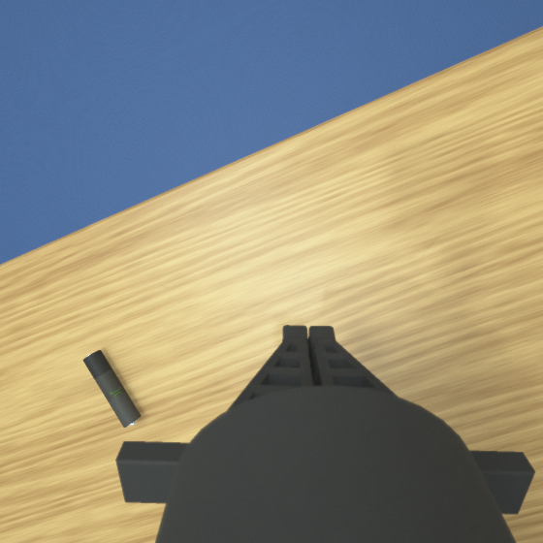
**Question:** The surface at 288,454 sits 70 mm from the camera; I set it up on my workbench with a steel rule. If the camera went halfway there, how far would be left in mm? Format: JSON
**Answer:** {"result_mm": 35}

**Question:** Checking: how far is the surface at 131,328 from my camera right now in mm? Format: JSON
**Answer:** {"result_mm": 266}

